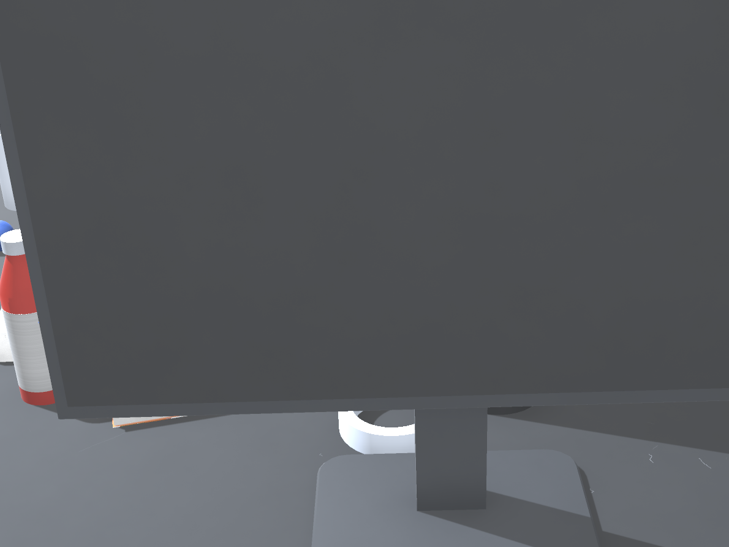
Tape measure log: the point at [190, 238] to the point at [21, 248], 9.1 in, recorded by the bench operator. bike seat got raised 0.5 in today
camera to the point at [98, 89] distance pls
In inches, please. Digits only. 20.7
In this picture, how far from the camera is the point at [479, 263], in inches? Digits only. 22.3
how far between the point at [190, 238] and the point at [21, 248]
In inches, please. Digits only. 9.1
